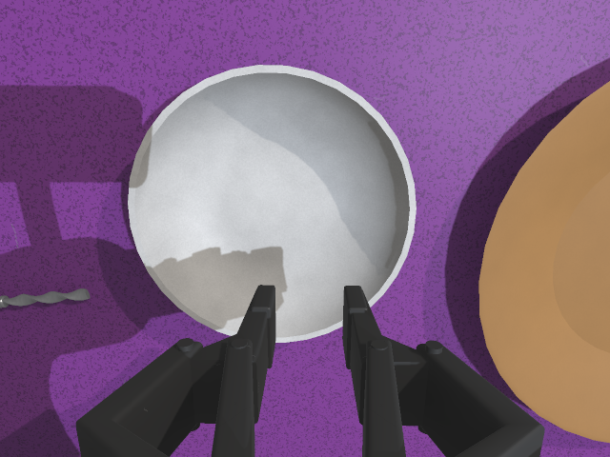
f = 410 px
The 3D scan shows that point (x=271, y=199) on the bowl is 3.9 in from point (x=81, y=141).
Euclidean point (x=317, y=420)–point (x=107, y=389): 5.1 in
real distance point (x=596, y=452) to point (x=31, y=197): 14.7 in
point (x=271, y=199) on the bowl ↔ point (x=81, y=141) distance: 3.9 in
